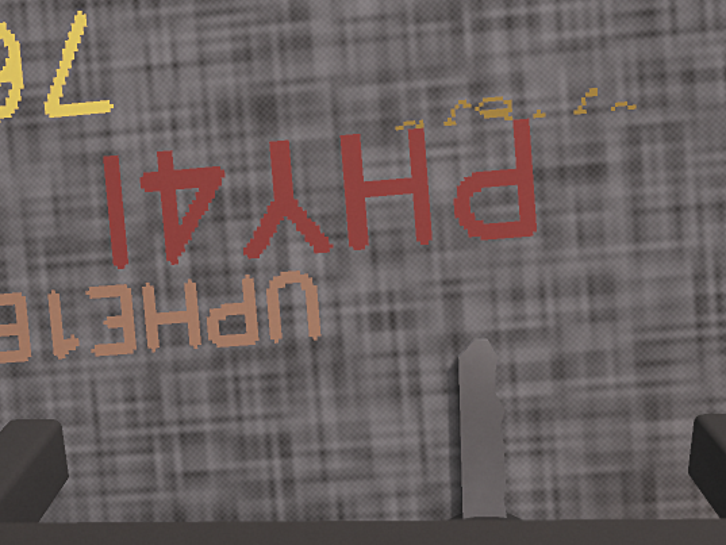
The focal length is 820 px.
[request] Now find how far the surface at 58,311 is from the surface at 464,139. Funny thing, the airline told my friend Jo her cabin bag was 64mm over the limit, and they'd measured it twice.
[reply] 80mm
